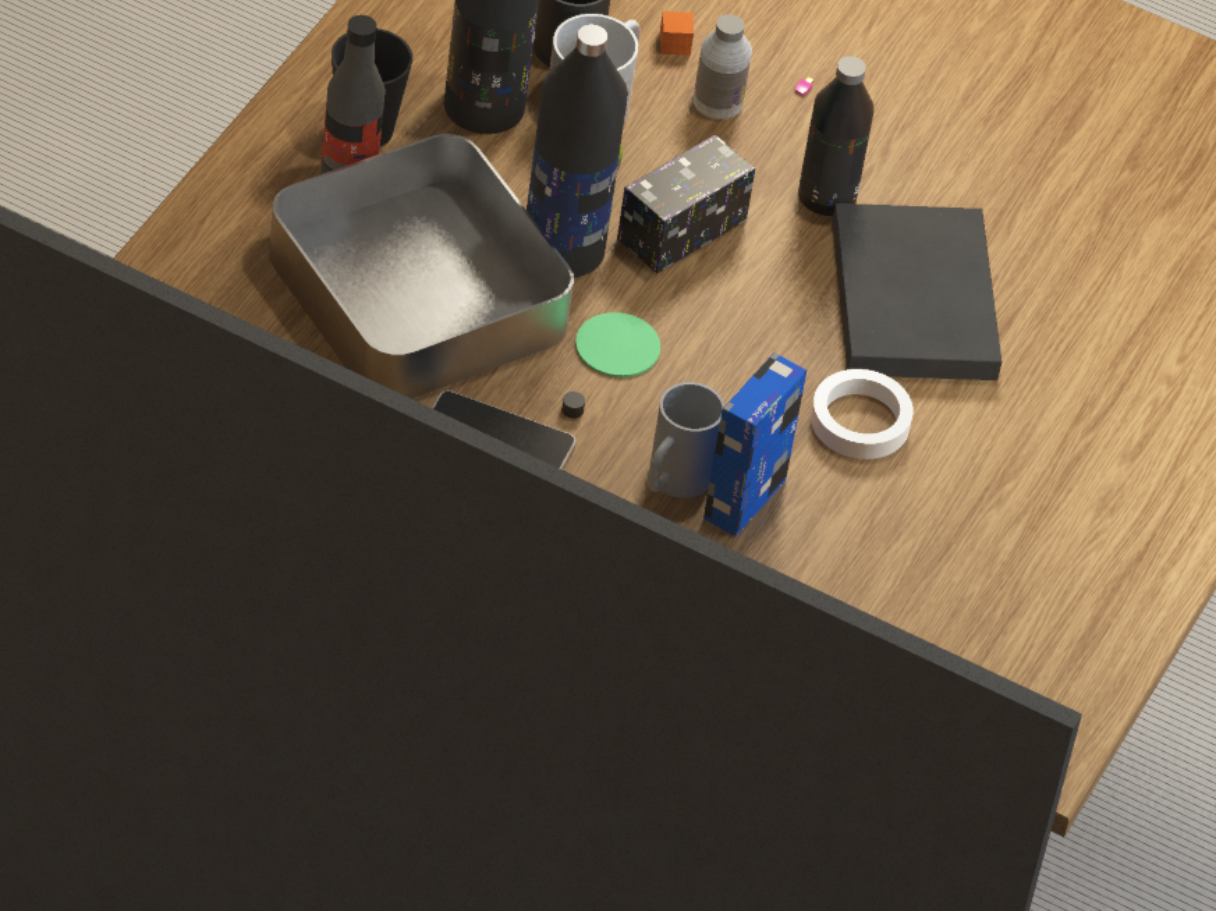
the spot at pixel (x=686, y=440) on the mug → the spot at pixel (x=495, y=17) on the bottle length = 0.5 meters
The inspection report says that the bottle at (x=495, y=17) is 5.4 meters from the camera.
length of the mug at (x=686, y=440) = 0.1 meters
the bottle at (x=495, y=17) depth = 5.4 meters
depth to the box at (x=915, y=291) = 5.4 meters
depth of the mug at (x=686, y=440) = 5.1 meters
